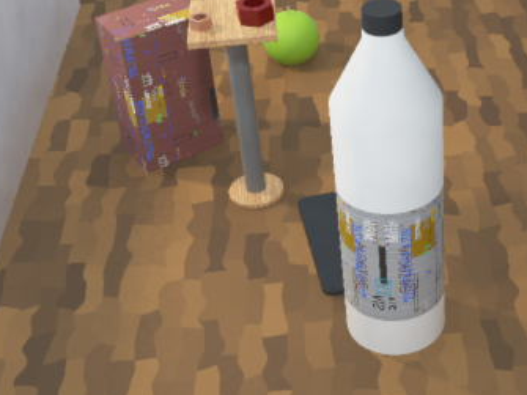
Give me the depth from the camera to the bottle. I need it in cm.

79.6 centimetres

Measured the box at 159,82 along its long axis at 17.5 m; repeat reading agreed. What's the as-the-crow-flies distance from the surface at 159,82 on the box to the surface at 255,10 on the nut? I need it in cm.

19.3 centimetres

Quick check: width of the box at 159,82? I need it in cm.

10.7 centimetres

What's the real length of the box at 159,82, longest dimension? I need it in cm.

About 17.5 centimetres, going by the photo. Is 17.5 m a typo?

